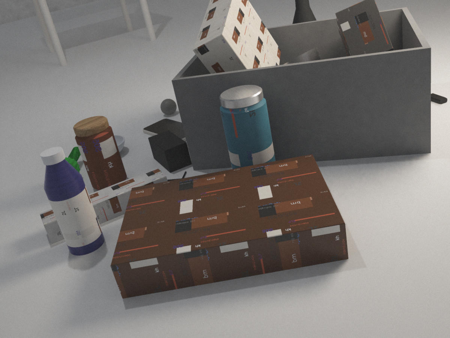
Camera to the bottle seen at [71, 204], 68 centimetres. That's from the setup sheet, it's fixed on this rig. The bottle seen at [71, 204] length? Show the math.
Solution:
Distance from the camera: about 68.0 cm (your figure)
Opposite edges: (49, 148), (90, 252)
Size in the image = sqrt((90 - 49)^2 + (252 - 148)^2) = 112 px
Focal length: about 490 px
True size = distance from the camera * size in the image / focal length = 68.0 * 112 / 490 = 15.5 cm
